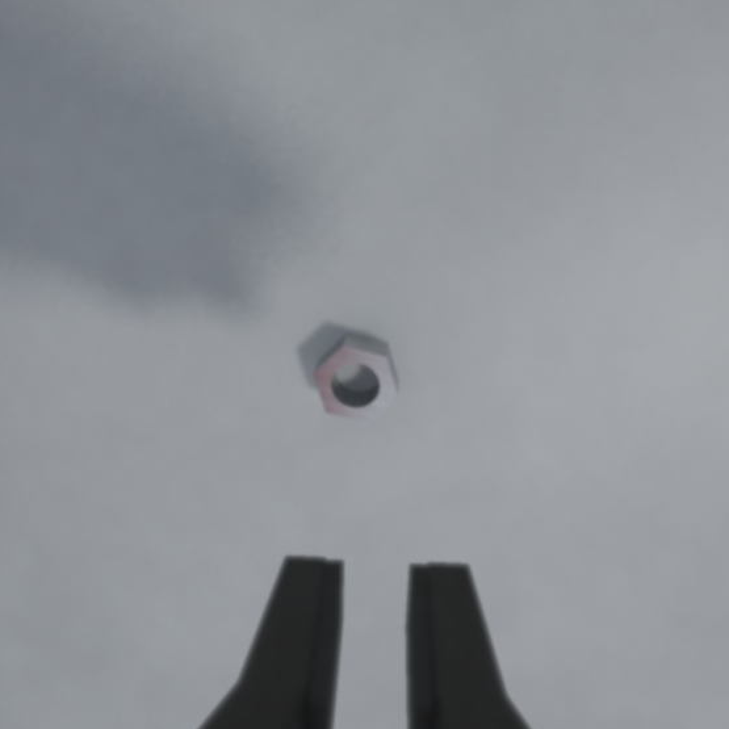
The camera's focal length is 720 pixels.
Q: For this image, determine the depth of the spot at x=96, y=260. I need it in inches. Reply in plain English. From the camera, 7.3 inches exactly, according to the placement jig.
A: That's 7.3 inches.
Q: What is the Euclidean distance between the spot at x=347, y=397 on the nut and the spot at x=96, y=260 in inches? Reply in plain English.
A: It comes to 2.9 inches.
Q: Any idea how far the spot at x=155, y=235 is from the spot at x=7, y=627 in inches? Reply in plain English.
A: I get 5.8 inches.
